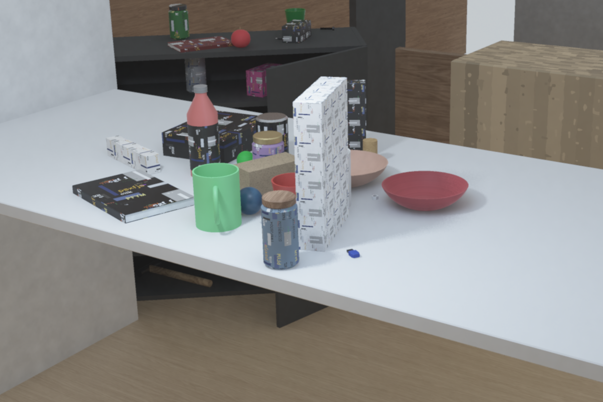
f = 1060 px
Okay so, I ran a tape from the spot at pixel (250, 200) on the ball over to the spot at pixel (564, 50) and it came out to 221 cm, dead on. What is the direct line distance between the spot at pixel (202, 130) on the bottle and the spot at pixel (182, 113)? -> 81 cm
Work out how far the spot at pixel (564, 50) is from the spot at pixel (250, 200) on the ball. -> 221 cm
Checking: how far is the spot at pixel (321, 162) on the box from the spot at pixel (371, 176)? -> 51 cm
